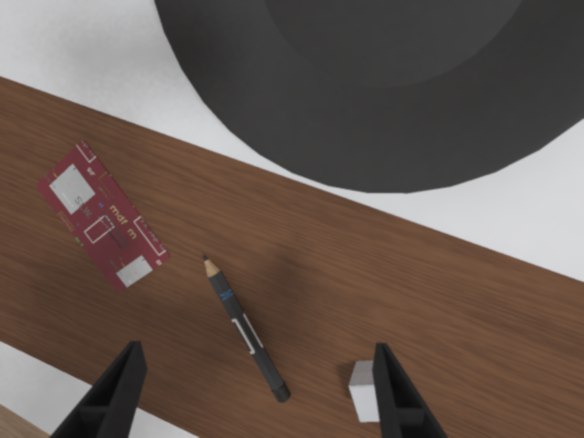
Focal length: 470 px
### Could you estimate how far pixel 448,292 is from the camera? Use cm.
24 centimeters

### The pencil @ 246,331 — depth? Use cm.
27.8 centimeters

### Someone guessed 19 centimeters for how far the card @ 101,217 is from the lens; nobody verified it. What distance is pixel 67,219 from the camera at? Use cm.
30.2 centimeters

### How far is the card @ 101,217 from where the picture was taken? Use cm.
29.3 centimeters

